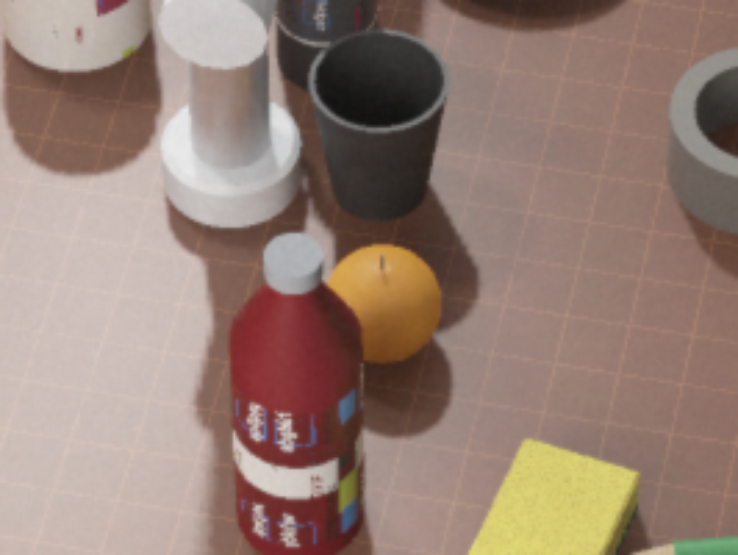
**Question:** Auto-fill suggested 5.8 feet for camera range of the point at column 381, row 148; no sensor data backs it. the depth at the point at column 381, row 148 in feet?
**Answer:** Looks like 8.4 feet.

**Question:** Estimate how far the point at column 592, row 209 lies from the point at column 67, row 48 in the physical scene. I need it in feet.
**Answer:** Straight line: 1.1 feet.

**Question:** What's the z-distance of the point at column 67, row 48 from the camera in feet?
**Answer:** Somewhere near 8.7 feet.

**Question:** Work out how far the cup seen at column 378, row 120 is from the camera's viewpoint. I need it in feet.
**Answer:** Roughly 8.6 feet from the viewpoint.

